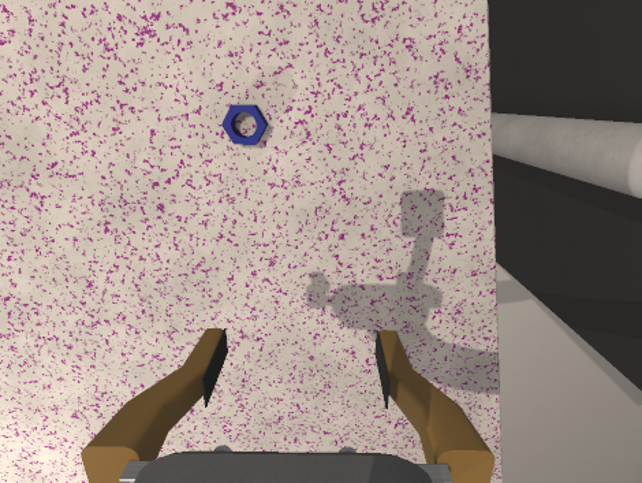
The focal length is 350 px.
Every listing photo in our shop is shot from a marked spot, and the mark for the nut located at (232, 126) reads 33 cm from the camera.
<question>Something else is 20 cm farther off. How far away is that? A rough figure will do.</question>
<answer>That would be 53 cm.</answer>
